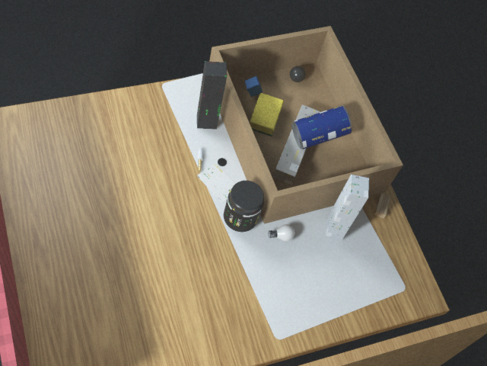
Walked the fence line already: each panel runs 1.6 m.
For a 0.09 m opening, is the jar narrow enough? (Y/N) Y.
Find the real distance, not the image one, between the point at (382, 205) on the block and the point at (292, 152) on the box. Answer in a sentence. Taking depth into account, the point at (382, 205) on the block and the point at (292, 152) on the box are 0.23 m apart.
